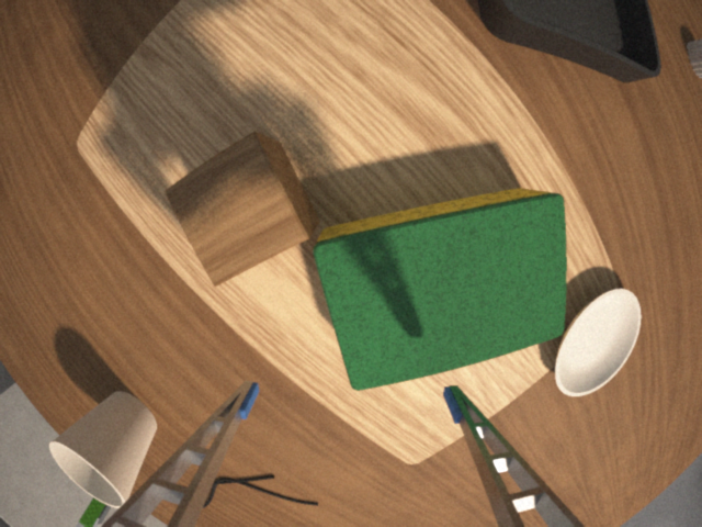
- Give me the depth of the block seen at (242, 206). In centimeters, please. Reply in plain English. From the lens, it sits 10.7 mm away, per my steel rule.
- That 10.7 mm doesn't fit this picture. I'd estimate 10.7 cm.
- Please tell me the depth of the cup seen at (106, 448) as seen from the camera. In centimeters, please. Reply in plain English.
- 13.4 cm.
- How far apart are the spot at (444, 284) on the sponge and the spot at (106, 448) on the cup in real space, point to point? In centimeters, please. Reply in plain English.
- Looks like 22.5 cm.
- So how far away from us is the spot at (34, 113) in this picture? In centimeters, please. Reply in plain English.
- It's roughly 12.7 cm from the lens.
